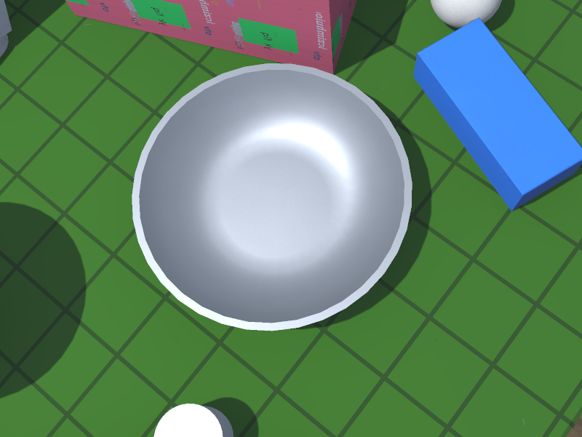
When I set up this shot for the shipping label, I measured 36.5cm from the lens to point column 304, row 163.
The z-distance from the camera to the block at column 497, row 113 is 34.2cm.
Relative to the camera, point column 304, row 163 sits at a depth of 36.5cm.
